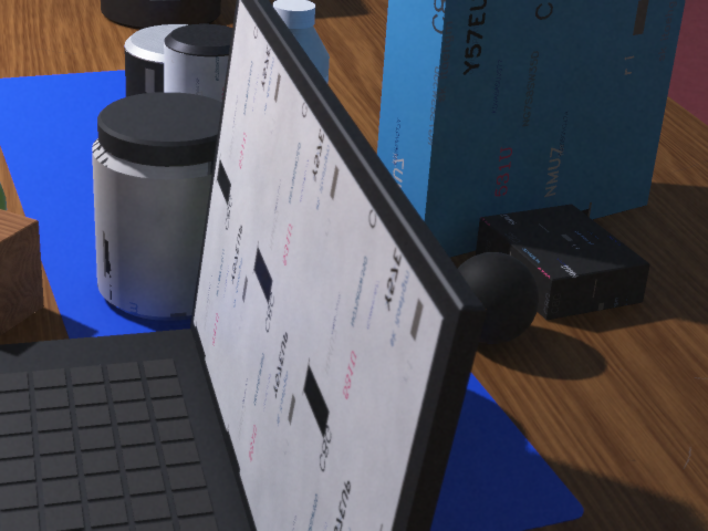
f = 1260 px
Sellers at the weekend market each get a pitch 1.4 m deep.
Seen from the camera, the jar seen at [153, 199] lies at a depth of 0.695 m.
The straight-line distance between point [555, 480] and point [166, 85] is 0.348 m.
